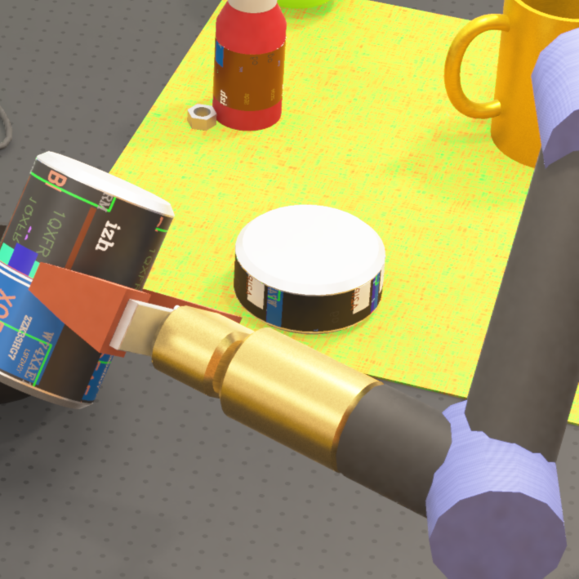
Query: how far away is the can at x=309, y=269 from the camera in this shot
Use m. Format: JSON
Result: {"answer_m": 1.67}
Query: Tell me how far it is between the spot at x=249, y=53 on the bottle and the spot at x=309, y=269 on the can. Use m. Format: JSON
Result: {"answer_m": 0.19}
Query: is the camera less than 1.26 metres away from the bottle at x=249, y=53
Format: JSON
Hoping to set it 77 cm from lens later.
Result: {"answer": false}
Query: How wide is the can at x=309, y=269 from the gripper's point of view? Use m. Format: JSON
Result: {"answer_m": 0.08}
